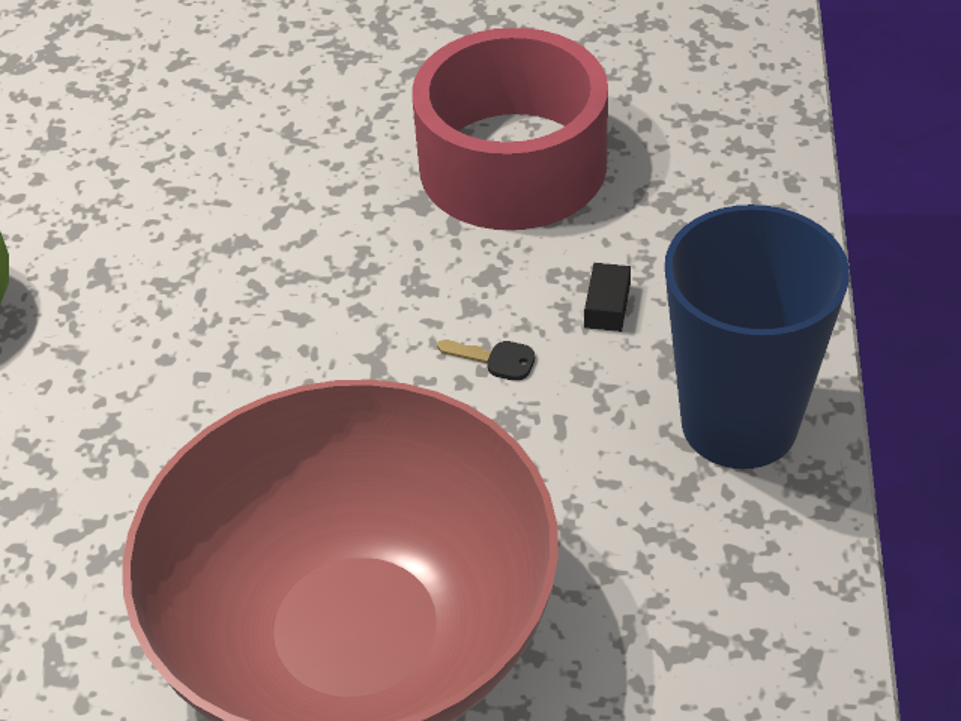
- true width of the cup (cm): 6.3
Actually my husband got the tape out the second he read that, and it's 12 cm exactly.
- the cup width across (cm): 12
